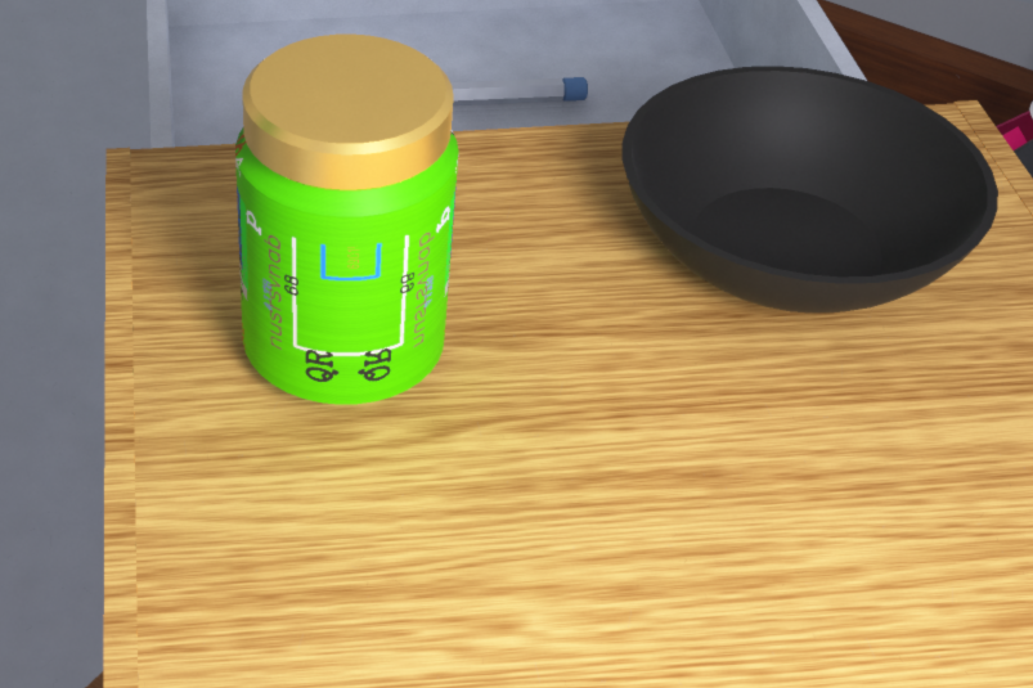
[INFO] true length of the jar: 104 mm
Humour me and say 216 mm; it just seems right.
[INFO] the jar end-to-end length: 104 mm
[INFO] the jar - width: 58 mm
